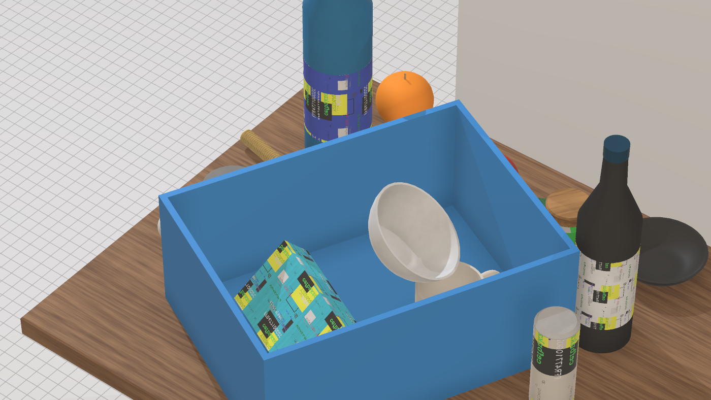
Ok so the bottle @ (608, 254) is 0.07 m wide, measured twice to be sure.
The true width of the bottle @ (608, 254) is 0.07 m.
